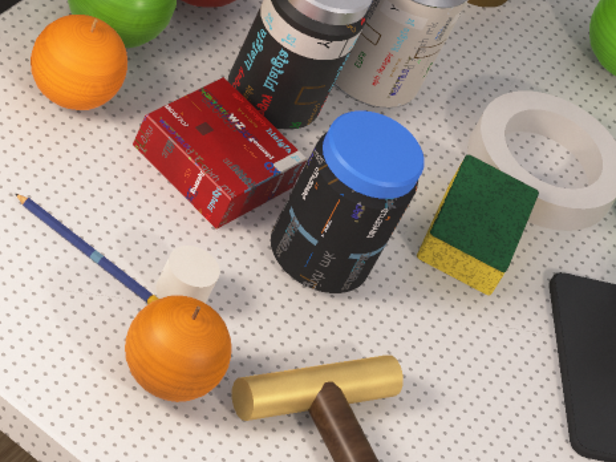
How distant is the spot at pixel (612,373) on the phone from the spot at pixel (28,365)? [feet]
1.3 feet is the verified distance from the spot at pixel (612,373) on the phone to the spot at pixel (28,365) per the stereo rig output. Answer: 1.3 feet
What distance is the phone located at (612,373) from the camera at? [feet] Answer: 5.2 feet
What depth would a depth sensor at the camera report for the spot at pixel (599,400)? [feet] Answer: 5.1 feet
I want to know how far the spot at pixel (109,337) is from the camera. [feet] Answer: 4.8 feet
